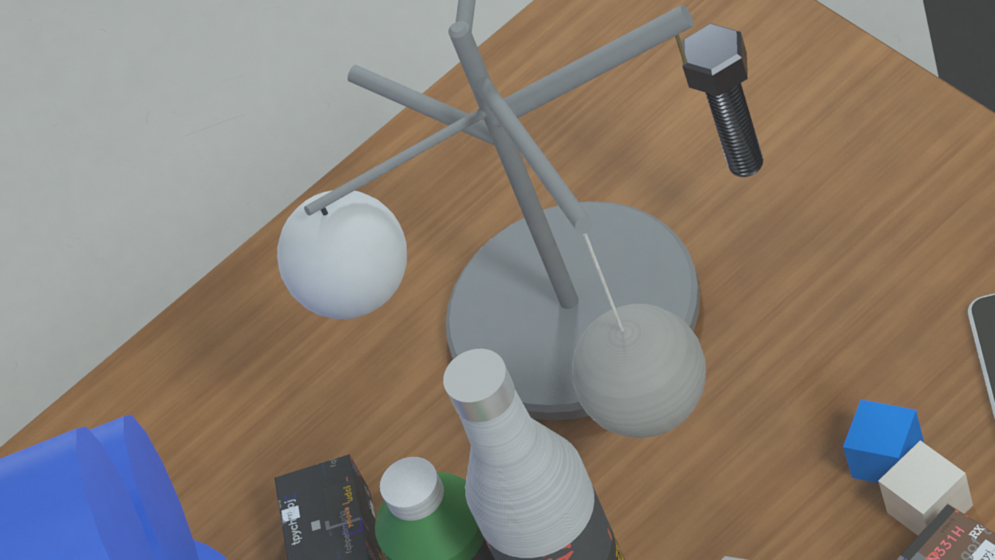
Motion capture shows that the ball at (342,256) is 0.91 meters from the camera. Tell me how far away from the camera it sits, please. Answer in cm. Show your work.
Depth = 91.0 cm, as given
There's nothing to calculate: the depth is 91.0 cm.
